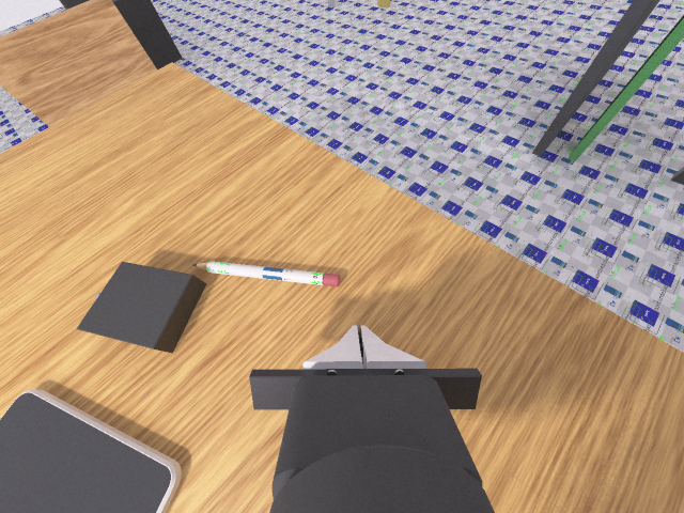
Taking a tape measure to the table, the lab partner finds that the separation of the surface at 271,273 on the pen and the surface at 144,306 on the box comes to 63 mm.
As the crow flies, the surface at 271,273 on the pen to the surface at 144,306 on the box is 63 mm.
